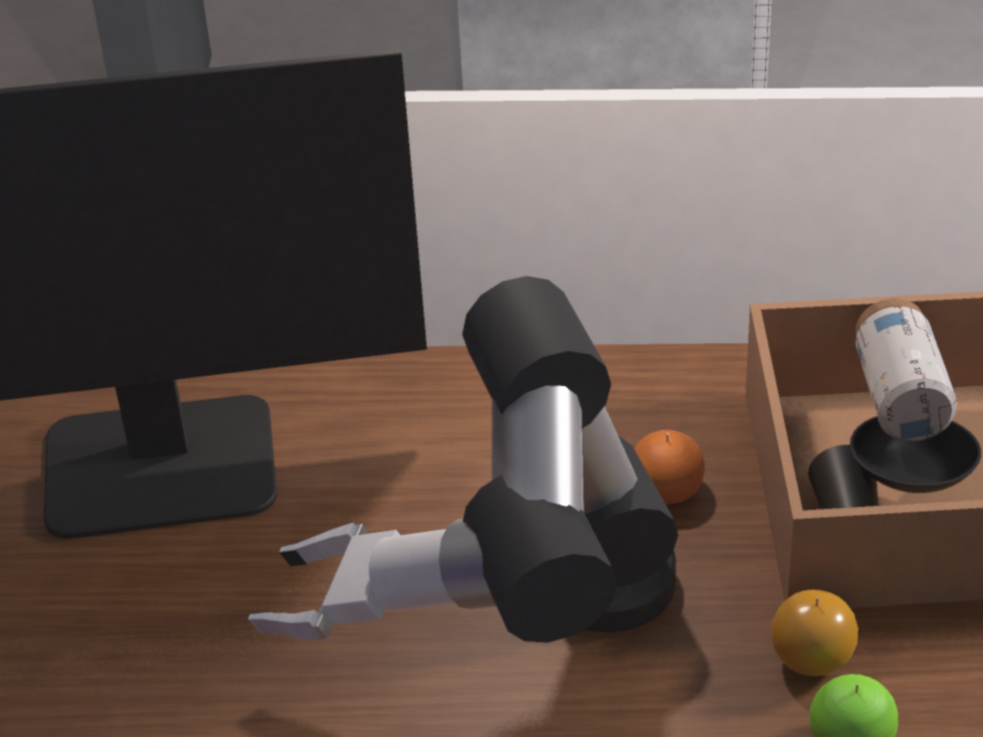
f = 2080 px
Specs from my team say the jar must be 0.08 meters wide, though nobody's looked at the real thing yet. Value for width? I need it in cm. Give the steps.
Depth ~ 194.7 cm
Endpoints: (867, 382), (940, 357)
Apparent size = sqrt((940 - 867)**2 + (382 - 357)**2) = 77 px
Physical size = depth * apparent size / focal length = 194.7 * 77 / 2080 = 7.2 cm
